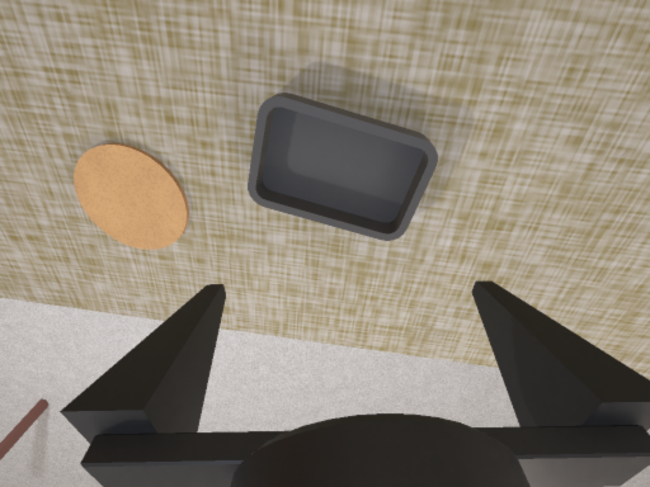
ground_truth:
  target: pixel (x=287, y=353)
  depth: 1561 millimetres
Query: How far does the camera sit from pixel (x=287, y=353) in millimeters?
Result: 1561 millimetres
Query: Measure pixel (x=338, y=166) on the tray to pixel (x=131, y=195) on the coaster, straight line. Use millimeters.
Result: 154 millimetres
